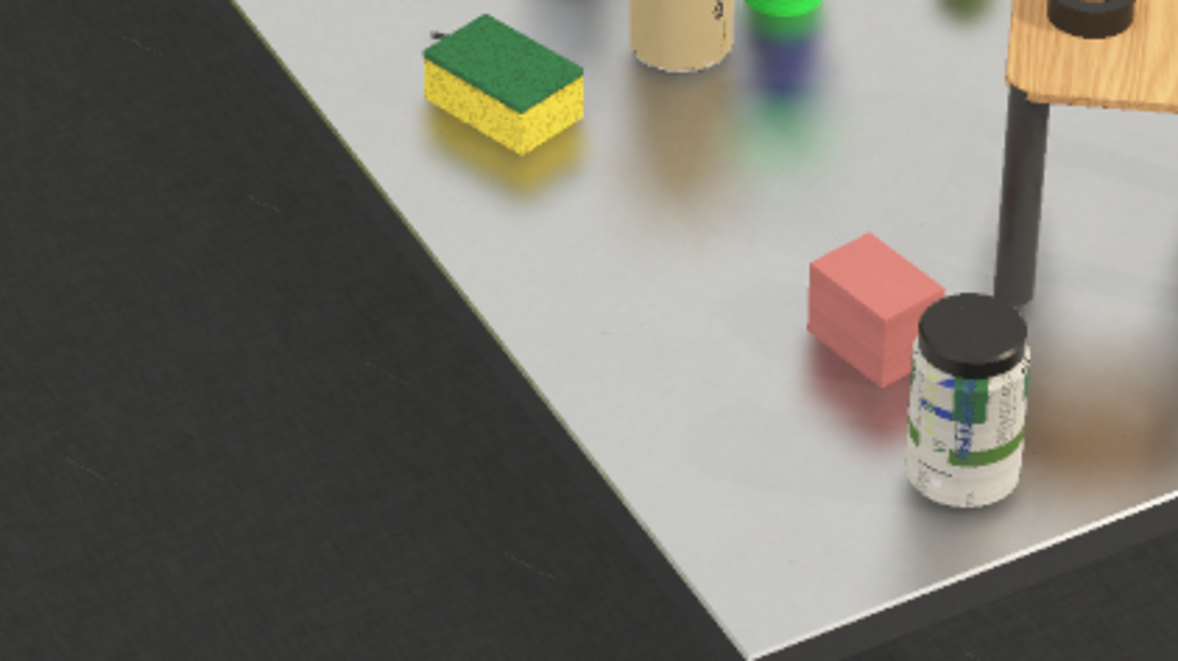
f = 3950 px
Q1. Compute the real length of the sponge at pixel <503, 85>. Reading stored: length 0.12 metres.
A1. The stated value is 0.12 metres.

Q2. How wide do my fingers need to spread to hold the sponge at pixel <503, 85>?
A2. 0.08 metres

